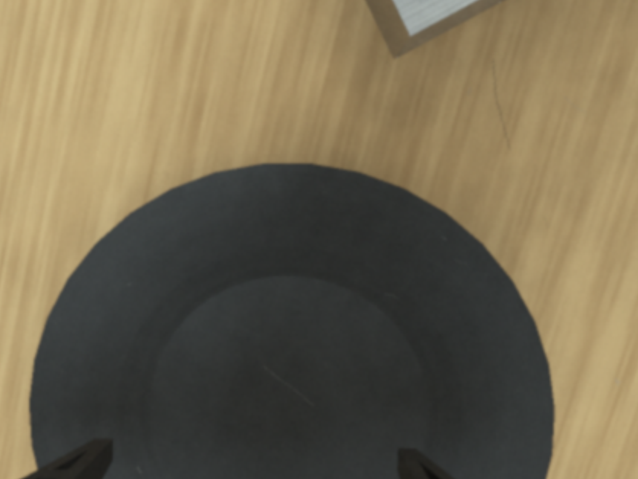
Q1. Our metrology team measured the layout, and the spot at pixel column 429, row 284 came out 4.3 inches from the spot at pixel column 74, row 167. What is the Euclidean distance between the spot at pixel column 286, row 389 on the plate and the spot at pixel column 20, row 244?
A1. about 3.6 inches

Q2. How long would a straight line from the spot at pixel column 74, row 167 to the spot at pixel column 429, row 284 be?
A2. 4.3 inches

